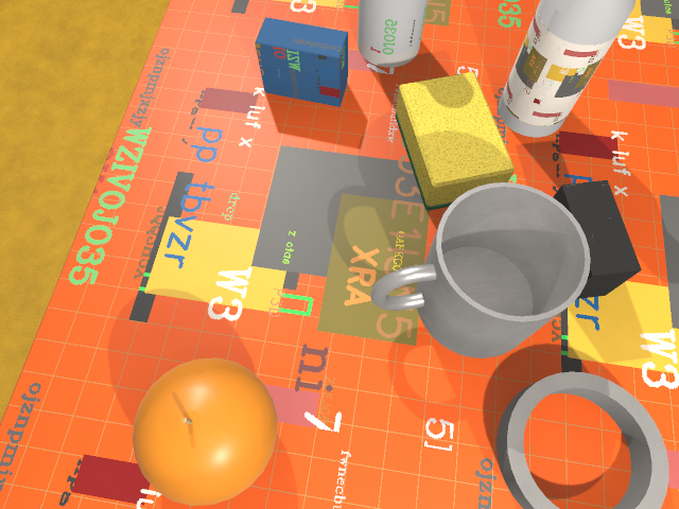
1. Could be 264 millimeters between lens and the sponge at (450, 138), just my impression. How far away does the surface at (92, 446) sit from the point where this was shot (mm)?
About 339 millimeters.
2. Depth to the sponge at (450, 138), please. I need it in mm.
About 387 millimeters.
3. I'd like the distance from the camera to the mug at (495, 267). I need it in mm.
About 383 millimeters.
